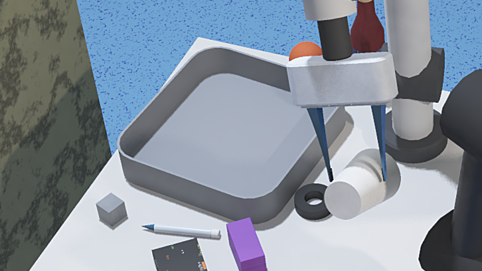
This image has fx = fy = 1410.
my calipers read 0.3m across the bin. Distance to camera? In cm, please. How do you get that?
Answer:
True size = 30.0 cm (your figure)
Edges: (149, 102), (317, 163)
Apparent size = sqrt((317 - 149)**2 + (163 - 102)**2) = 179 px
Distance = focal length * true size / apparent size = 1410 * 30.0 / 179 = 236.3 cm
